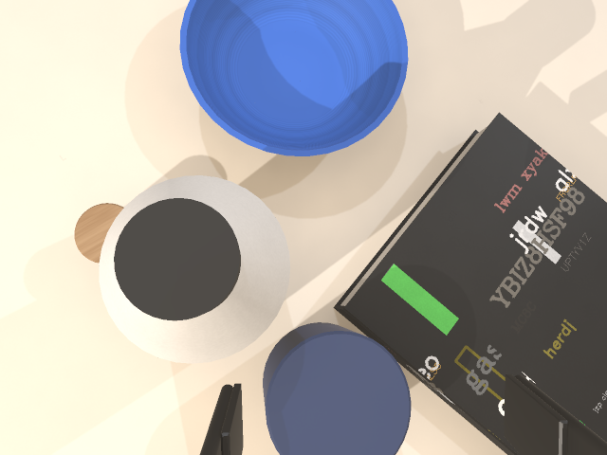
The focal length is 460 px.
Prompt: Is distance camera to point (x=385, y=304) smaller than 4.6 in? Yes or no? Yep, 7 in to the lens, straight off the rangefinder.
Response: no

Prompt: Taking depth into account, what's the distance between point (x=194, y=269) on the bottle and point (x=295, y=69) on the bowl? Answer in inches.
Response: It comes to 5.6 in.

